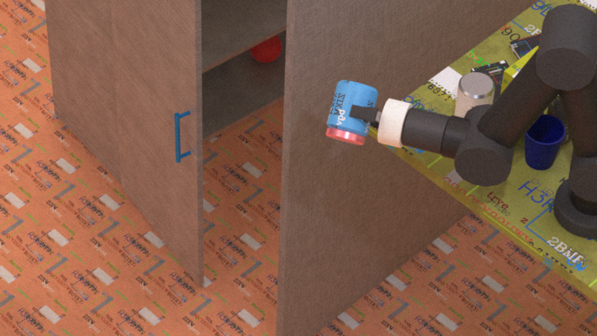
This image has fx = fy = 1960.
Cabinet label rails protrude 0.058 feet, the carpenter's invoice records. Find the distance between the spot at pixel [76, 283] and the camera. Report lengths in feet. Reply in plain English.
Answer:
The camera sees the spot at pixel [76, 283] at a depth of 14.8 feet.
